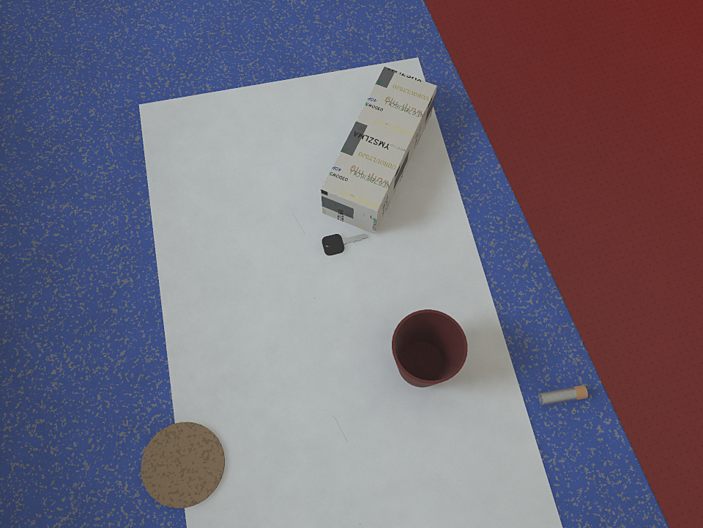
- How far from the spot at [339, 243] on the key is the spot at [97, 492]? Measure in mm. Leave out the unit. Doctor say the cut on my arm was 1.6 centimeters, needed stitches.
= 369
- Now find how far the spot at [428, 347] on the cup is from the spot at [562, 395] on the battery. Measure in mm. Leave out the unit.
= 149
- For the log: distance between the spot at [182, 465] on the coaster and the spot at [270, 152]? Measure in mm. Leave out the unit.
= 382
